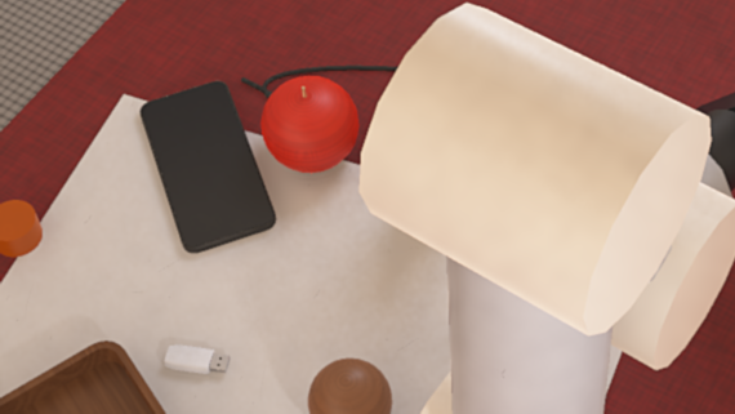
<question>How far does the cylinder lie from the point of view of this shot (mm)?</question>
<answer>1182 millimetres.</answer>
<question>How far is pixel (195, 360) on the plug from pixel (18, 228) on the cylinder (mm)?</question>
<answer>175 millimetres.</answer>
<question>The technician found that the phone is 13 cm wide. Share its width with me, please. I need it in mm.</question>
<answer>130 millimetres.</answer>
